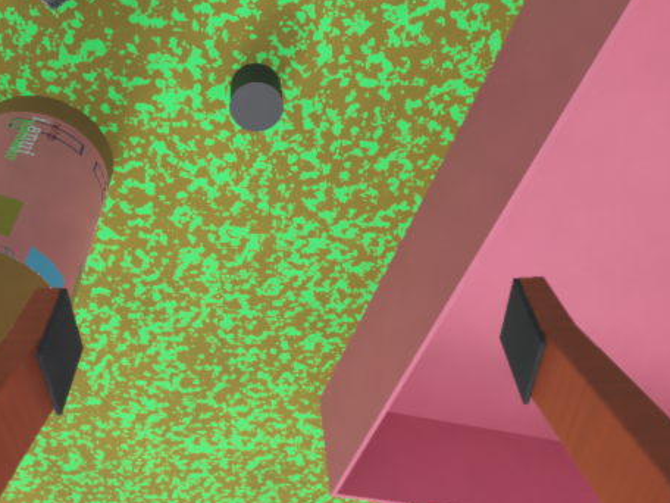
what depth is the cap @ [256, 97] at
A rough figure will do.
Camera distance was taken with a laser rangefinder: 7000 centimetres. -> 7000 centimetres can't be right. It looks like about 26 centimetres.
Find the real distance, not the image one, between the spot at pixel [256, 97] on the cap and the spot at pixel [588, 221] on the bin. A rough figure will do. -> 18 centimetres
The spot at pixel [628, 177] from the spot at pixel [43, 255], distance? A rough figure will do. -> 26 centimetres
